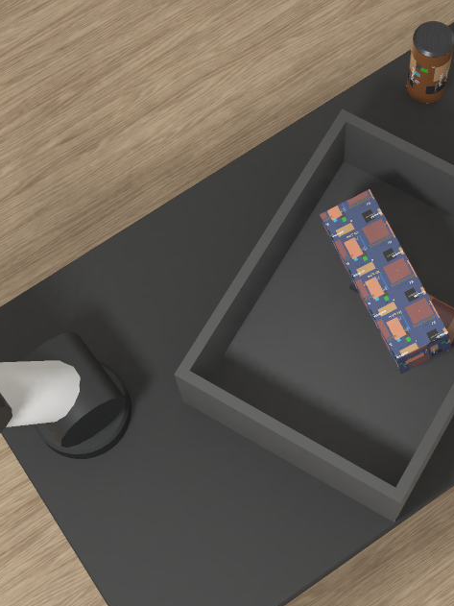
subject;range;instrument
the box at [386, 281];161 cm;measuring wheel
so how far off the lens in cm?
161 cm

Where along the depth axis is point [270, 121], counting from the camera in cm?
259 cm

